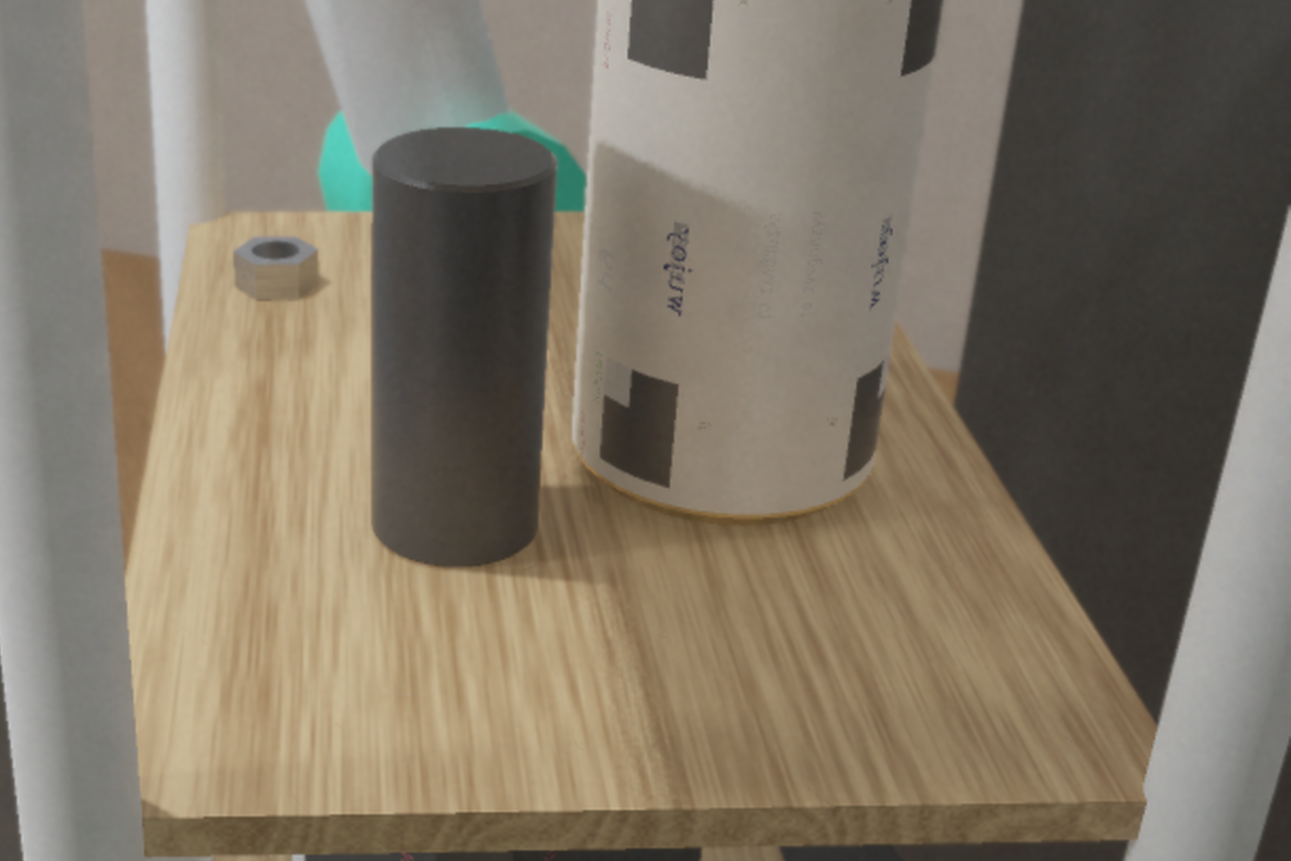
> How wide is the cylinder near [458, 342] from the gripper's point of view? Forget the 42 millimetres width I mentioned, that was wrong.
33 millimetres
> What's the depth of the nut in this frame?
481 millimetres
